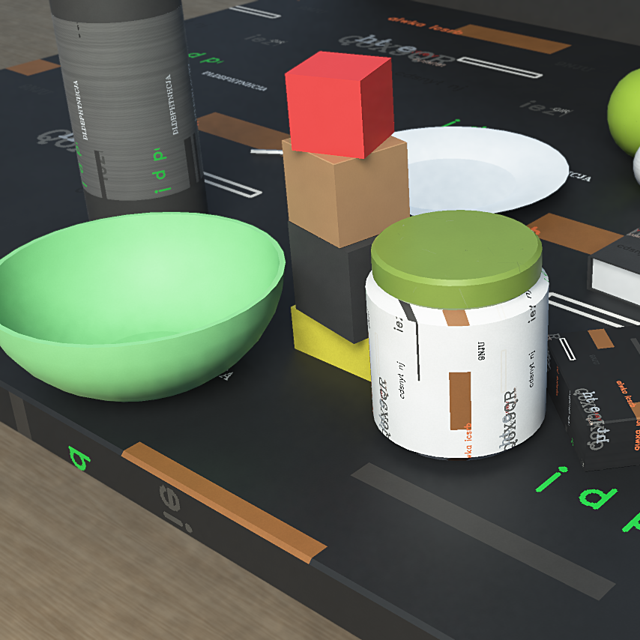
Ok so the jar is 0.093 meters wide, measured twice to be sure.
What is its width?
0.093 meters.
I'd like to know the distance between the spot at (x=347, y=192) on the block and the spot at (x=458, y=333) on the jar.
0.116 meters.
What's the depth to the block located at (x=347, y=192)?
0.649 meters.
